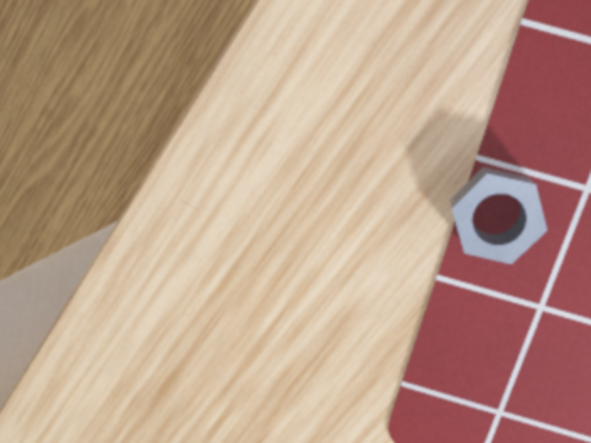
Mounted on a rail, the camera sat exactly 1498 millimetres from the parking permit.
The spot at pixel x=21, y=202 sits 1189 millimetres from the camera.
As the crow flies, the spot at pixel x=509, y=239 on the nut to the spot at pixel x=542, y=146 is 39 millimetres.
